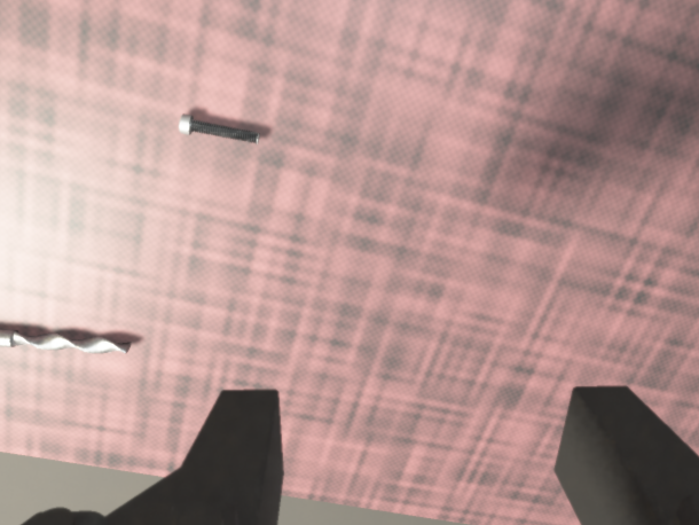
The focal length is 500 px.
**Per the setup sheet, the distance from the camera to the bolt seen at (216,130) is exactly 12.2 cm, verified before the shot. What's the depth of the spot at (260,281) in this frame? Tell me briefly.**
It's 14.3 cm away.

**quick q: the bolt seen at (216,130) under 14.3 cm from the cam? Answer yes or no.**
yes

